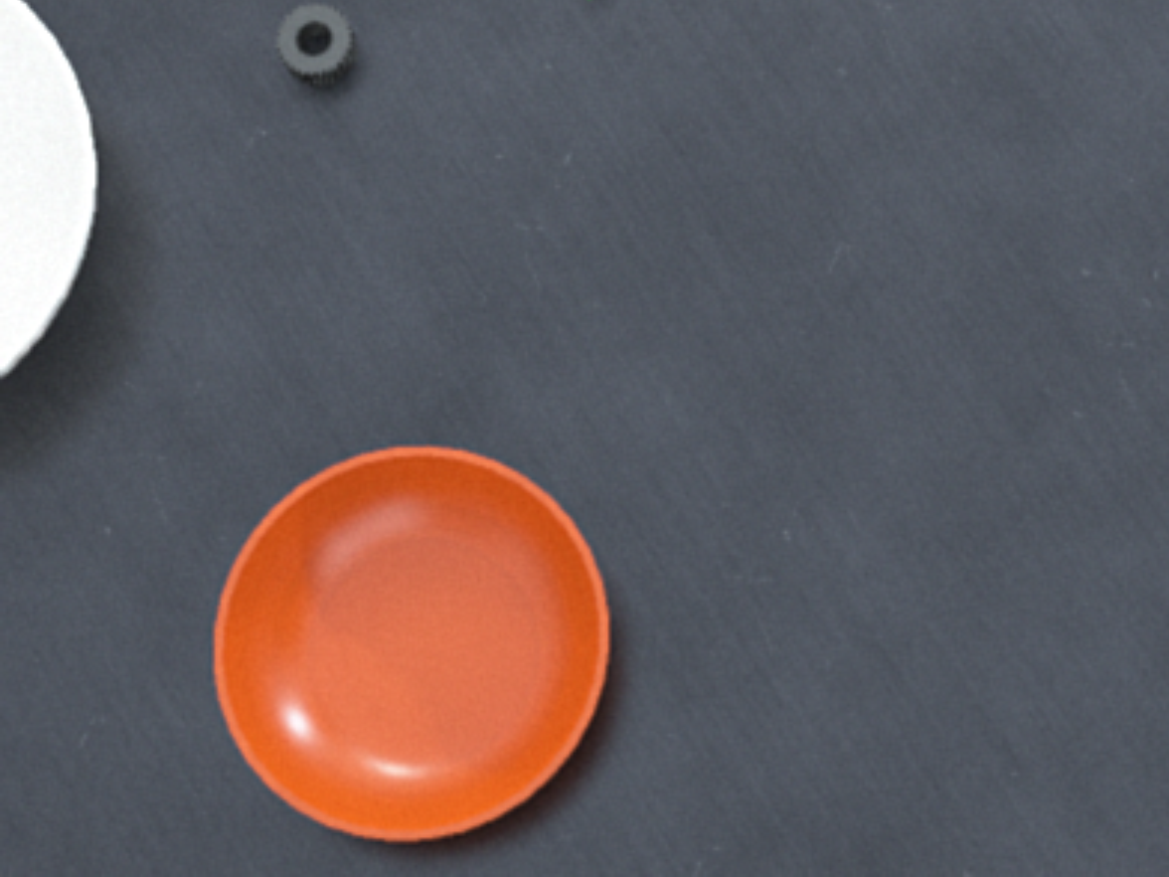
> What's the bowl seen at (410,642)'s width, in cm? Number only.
14
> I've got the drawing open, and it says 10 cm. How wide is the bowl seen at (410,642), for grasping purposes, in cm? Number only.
10
